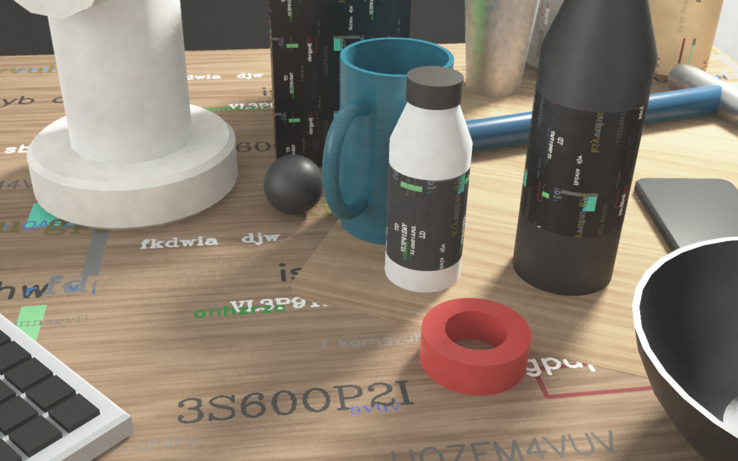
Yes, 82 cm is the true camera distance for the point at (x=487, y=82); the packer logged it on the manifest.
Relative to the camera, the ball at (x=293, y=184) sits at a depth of 60 cm.
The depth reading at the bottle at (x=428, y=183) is 50 cm.
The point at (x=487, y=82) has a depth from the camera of 82 cm.
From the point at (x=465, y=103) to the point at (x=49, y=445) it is 53 cm.
